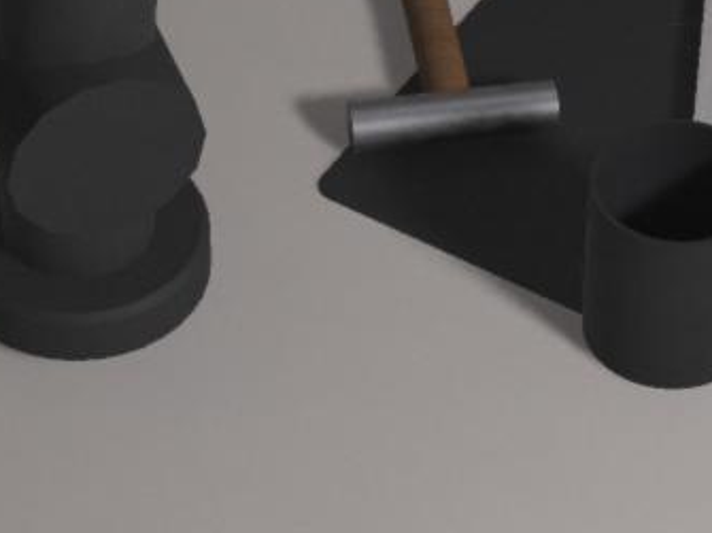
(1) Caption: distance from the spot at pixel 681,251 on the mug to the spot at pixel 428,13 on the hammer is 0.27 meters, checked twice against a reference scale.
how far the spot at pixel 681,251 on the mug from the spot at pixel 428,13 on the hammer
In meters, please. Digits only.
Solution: 0.27
